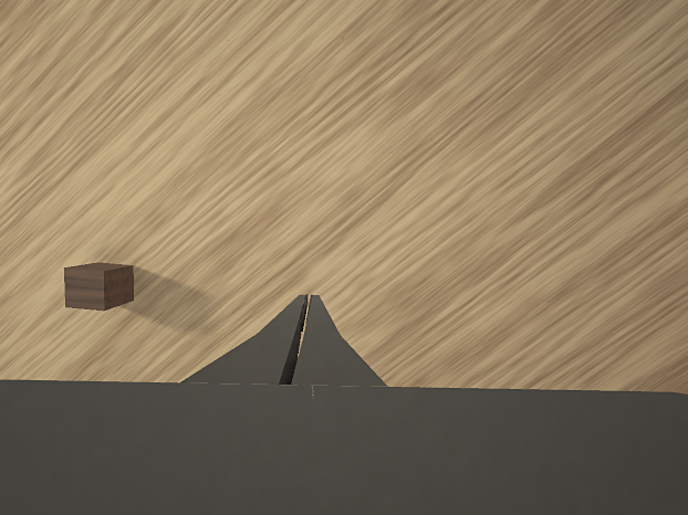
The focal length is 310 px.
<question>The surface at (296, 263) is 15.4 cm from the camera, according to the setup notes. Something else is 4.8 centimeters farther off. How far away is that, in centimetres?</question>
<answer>20.2 centimeters</answer>
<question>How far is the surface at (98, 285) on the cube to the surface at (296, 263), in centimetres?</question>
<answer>9 centimeters</answer>
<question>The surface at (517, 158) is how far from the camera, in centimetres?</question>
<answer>14.4 centimeters</answer>
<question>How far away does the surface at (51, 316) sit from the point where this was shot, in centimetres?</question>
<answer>16.3 centimeters</answer>
